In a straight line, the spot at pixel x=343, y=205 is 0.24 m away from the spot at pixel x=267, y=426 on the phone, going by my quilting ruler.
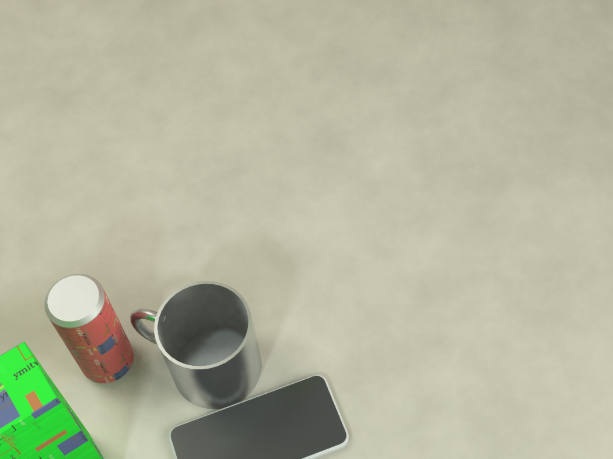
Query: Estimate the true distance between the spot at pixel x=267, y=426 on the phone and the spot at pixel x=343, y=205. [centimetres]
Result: 24
